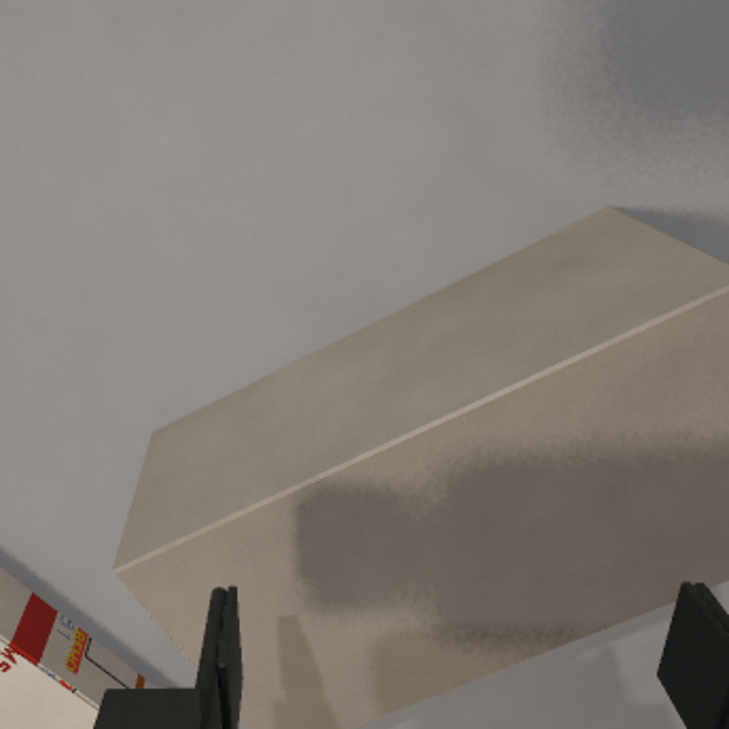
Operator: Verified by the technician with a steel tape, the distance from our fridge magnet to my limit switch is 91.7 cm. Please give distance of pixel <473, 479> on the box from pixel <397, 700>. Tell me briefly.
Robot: Roughly 6.9 cm.
